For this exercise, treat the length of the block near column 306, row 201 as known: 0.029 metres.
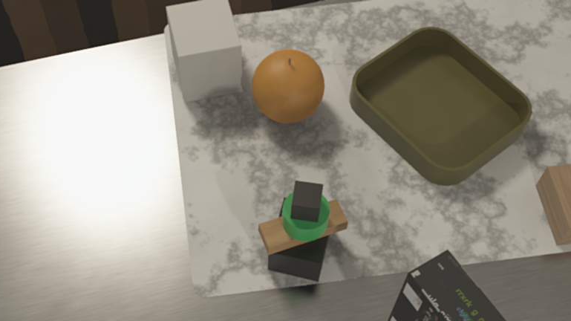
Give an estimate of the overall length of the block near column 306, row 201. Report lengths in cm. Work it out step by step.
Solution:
Physical size = 2.9 cm (your figure)
There's nothing to calculate: the length is 2.9 cm.
